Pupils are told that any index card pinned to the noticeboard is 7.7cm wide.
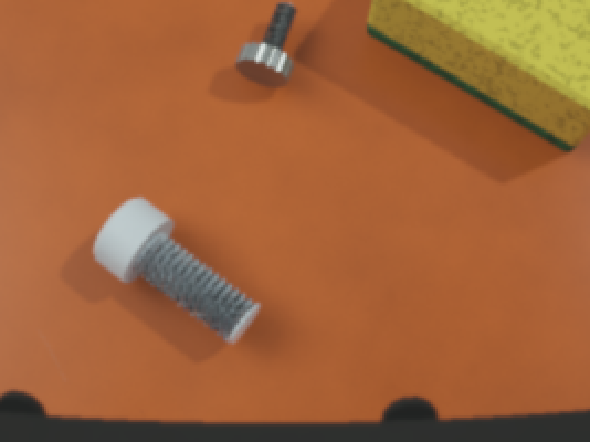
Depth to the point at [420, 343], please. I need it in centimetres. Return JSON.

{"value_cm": 27.5}

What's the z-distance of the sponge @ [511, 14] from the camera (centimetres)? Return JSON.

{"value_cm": 26.6}

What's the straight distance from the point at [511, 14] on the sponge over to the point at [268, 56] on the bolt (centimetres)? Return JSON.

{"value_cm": 8.1}

